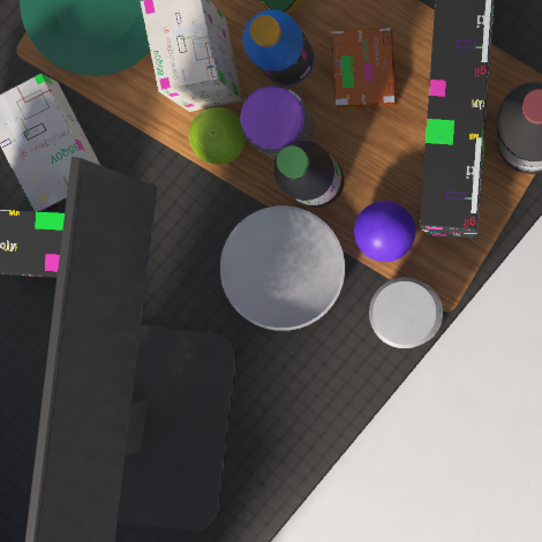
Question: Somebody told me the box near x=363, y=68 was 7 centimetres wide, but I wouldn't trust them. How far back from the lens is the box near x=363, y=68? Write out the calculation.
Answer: Real size ≈ 6.5 cm
Edges: (333, 70), (393, 67)
Apparent size = √((393 − 333)² + (70 − 67)²) = 60 px
Focal length ≈ 1650 px
Depth = focal length × real size ÷ apparent size = 1650 × 6.5 ÷ 60 = 178.8 cm
